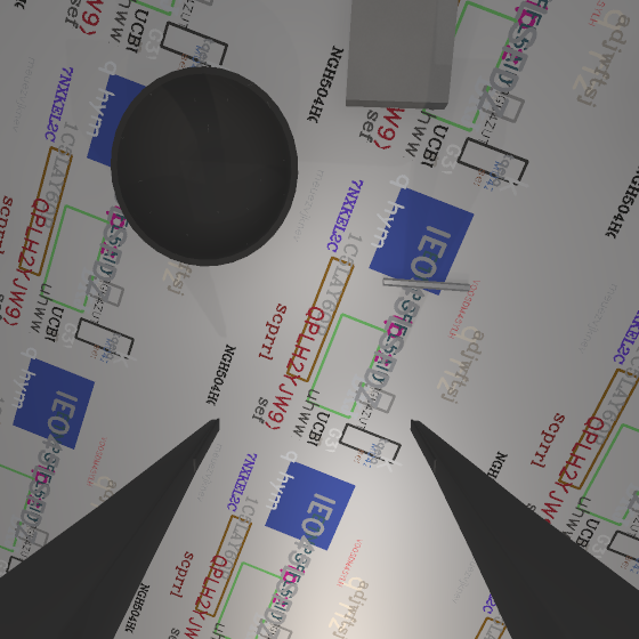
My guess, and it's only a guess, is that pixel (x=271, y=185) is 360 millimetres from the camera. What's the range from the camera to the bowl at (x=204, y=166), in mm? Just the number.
173
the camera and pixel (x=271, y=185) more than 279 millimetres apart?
no
